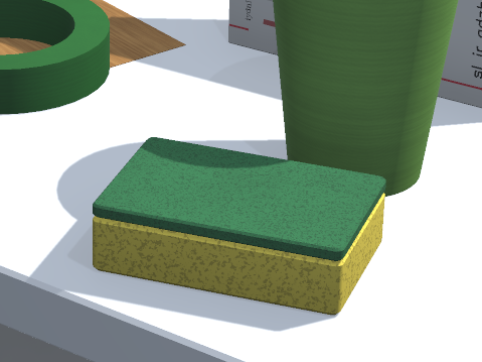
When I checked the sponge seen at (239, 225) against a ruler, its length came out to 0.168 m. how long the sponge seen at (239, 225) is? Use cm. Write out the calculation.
Actual size ≈ 16.8 cm (from the question)
No estimate is needed, so the answer is 16.8 cm.
